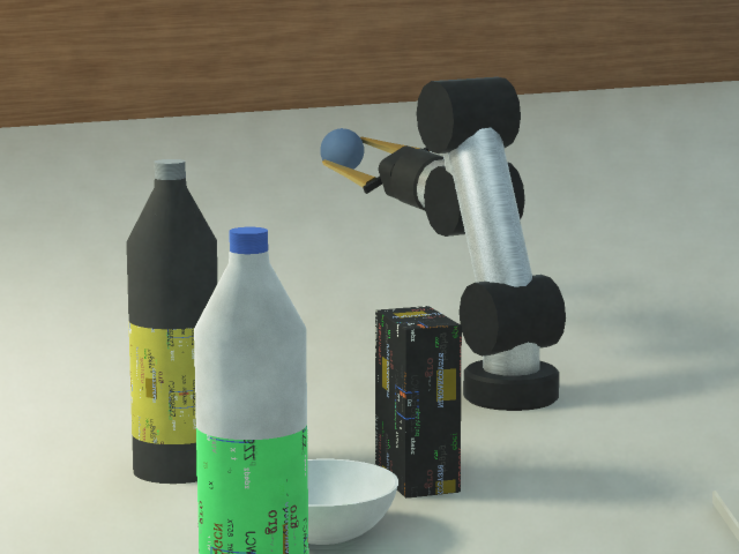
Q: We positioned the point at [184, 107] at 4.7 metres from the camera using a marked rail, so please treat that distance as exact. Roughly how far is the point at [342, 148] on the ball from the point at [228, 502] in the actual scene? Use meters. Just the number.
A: 1.01
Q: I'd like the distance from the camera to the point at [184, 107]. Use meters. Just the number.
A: 4.7
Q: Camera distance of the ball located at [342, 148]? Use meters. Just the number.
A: 2.43
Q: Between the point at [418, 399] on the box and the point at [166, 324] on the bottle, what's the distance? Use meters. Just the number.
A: 0.25
